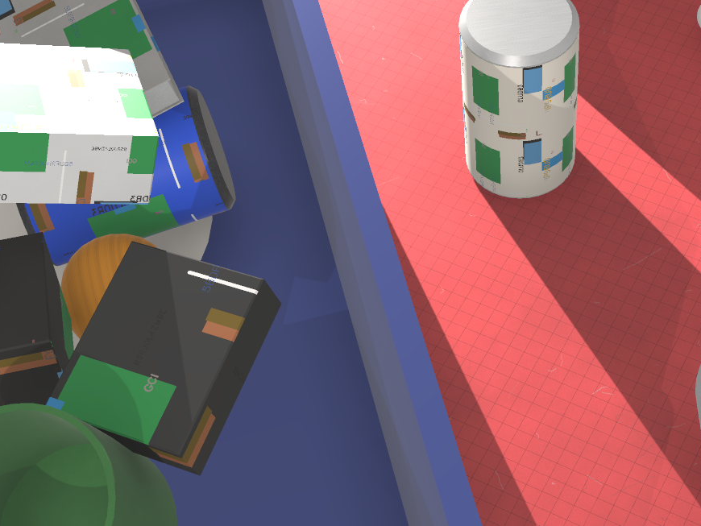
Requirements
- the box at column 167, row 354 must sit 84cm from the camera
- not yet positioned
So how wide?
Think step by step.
Distance: about 69.4 cm
Edge pixels: (93, 316), (241, 386)
Apparent size = sqrt((241 - 93)^2 + (386 - 316)^2) = 164 px
Focal length: about 1550 px
Real size = distance * apparent size / focal length = 69.4 * 164 / 1550 = 7.3 cm
